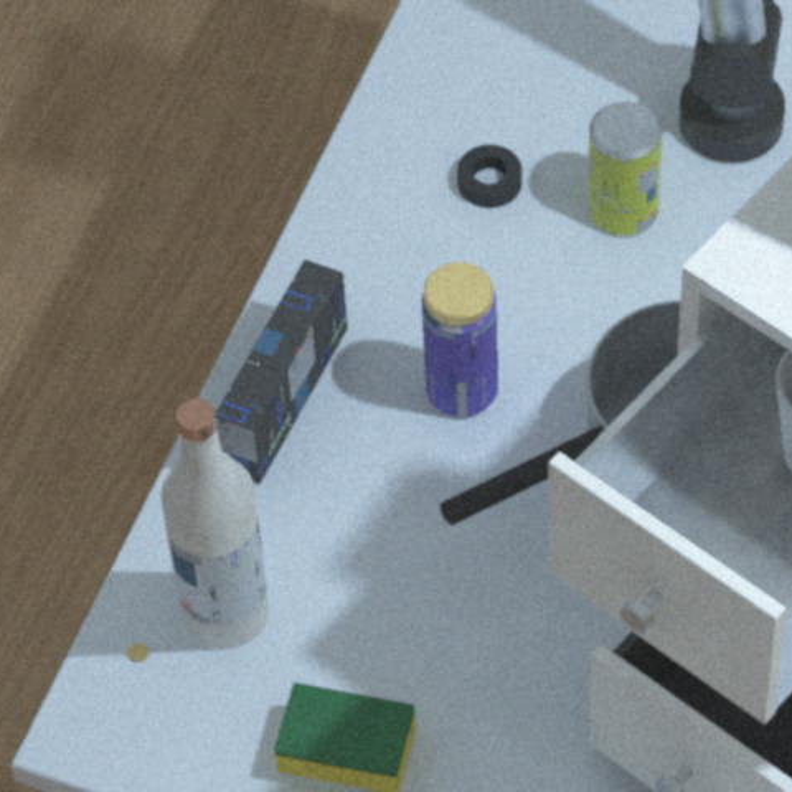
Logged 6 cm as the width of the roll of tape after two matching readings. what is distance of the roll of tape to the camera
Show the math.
Physical size = 6.0 cm (your figure)
Edge pixels: (457, 175), (522, 175)
Size in pixels = 522 − 457 = 65 px
Focal length ≈ 3510 px
Distance = focal length × physical size ÷ size in pixels = 3510 × 6.0 ÷ 65 = 324.0 cm
